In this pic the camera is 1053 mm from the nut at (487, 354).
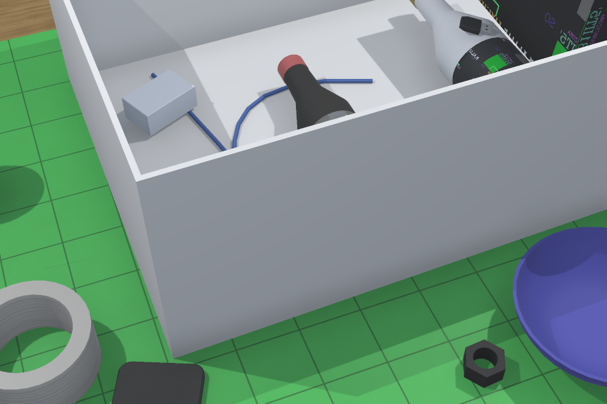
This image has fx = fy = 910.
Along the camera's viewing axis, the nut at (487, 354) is 1053 mm out.
